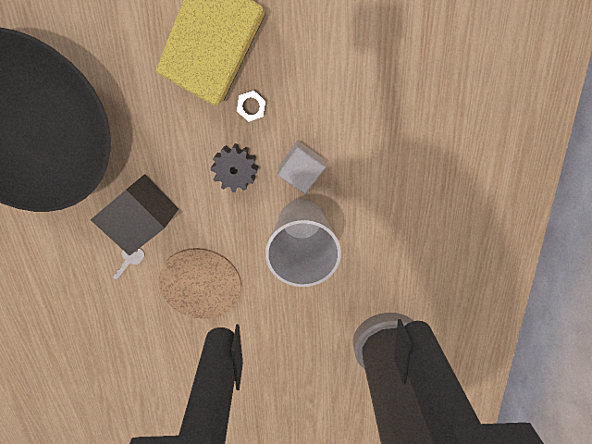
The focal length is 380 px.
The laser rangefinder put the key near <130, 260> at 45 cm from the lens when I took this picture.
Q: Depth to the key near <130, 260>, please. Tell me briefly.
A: It's 45 cm.
